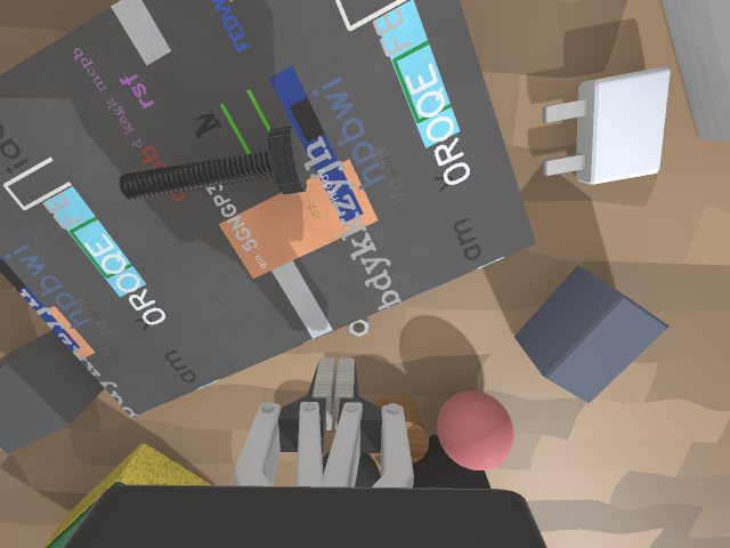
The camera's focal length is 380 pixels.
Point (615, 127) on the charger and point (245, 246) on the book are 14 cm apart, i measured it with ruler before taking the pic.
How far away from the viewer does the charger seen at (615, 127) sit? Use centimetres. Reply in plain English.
Along the camera's viewing axis, the charger seen at (615, 127) is 13.4 cm out.

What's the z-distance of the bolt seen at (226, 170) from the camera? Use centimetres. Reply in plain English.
The depth of the bolt seen at (226, 170) is 12.1 cm.

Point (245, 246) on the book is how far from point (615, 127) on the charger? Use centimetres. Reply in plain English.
A straight line from point (615, 127) on the charger to point (245, 246) on the book would be 14 cm long.

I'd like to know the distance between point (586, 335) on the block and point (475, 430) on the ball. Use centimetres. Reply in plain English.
Taking depth into account, point (586, 335) on the block and point (475, 430) on the ball are 6 cm apart.

